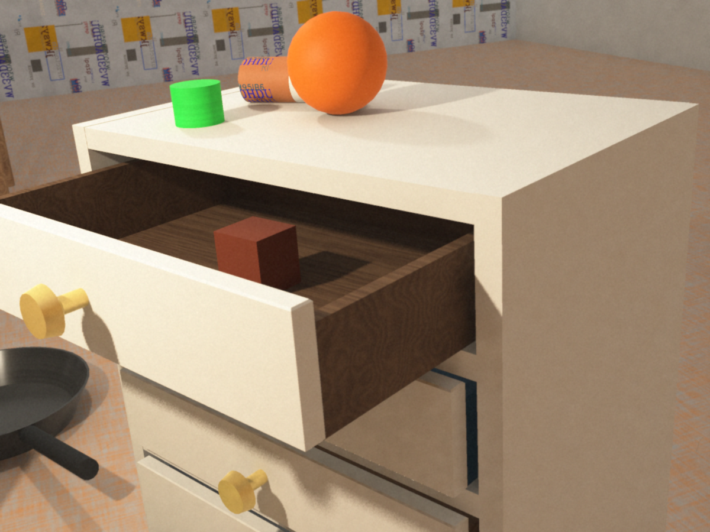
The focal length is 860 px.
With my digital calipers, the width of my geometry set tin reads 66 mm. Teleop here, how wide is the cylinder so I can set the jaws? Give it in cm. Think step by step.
Depth ≈ 57.3 cm
Edges: (172, 106), (222, 100)
Size in the image = √((222 − 172)² + (106 − 100)²) = 50 px
Actual size = depth × size in the image ÷ focal length = 57.3 × 50 ÷ 860 = 3.3 cm
